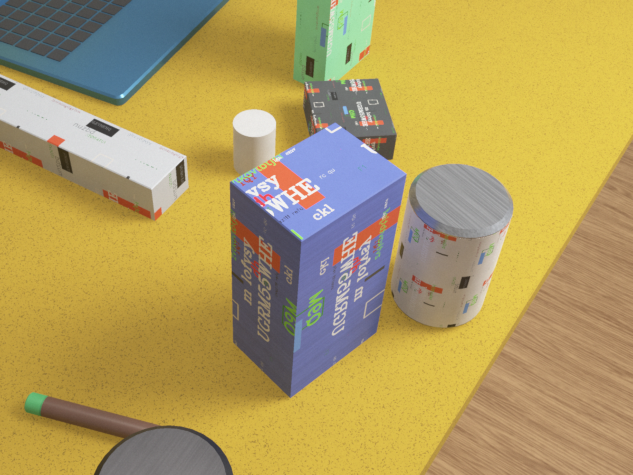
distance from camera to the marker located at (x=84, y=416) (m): 0.556
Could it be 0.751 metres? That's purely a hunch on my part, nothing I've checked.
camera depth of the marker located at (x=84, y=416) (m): 0.556
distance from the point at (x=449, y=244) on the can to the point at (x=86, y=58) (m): 0.45
